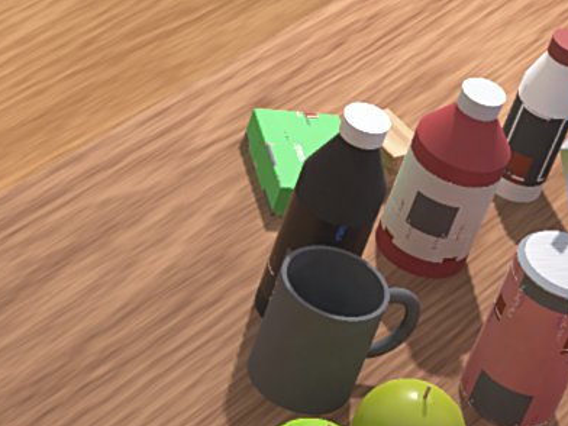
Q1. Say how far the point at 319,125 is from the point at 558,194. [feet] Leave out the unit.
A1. 0.6

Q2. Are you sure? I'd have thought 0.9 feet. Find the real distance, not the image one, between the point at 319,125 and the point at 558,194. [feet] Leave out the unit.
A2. 0.6

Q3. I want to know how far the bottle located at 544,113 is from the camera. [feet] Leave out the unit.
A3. 5.8

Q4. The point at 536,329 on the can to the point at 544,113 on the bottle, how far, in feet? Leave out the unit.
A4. 0.8

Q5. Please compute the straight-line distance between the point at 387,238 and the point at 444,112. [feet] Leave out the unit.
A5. 0.3

